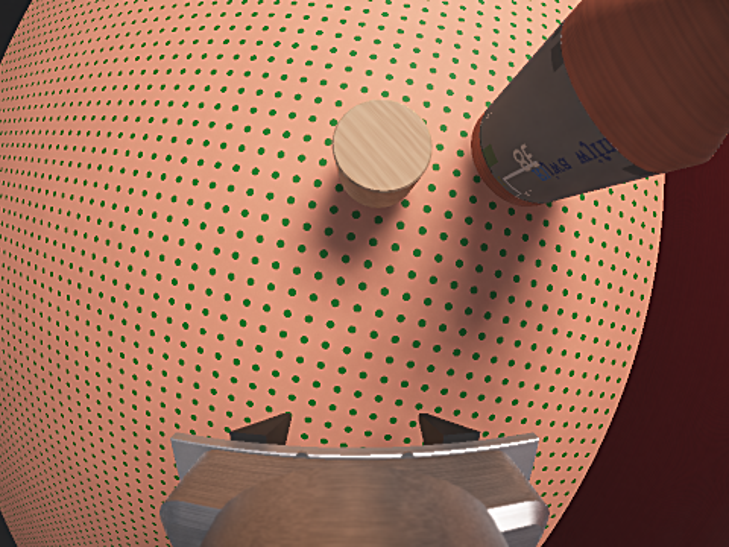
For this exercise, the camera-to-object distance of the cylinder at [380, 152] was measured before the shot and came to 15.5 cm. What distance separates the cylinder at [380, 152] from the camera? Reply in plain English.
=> The stated value is 15.5 cm.
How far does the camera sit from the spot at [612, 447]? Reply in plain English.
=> The camera is 51.4 cm from the spot at [612, 447].
